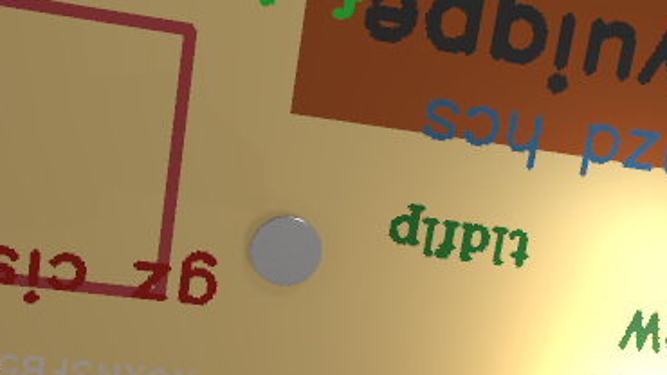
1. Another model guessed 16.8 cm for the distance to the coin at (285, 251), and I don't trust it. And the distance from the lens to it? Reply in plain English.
Maybe 21 cm.
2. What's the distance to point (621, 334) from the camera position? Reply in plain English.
Somewhere near 22.7 cm.
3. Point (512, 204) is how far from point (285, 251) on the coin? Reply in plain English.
Around 7.1 cm, point to point.
